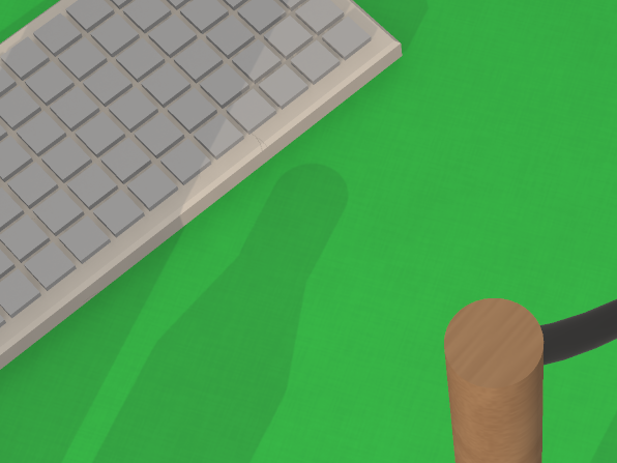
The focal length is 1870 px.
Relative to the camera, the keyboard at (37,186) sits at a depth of 83.7 cm.
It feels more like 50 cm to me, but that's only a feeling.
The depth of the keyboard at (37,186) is 83.7 cm.
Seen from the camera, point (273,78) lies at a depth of 85.2 cm.
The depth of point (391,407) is 78.5 cm.
